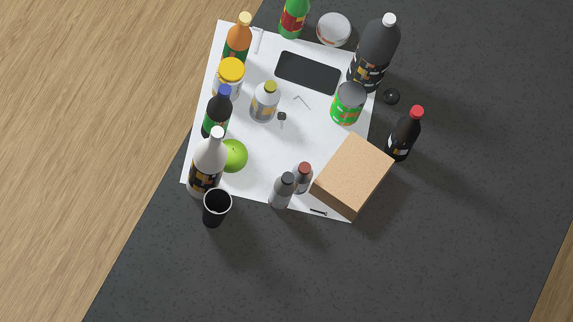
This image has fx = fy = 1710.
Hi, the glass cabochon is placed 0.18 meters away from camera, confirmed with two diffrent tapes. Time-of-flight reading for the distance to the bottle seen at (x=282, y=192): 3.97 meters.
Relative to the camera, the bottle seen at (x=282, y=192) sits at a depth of 3.97 meters.
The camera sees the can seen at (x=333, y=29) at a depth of 4.25 meters.
